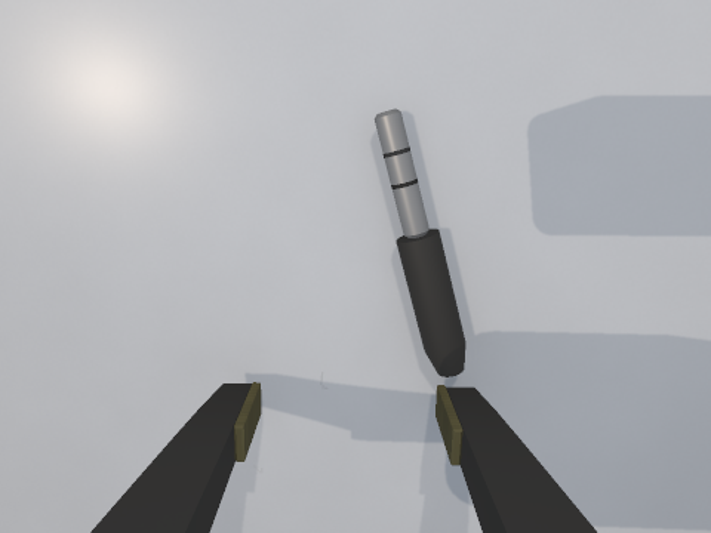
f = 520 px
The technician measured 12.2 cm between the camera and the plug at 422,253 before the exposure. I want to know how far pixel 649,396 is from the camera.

Approx. 14.2 cm.

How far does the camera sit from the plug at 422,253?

12.2 cm.

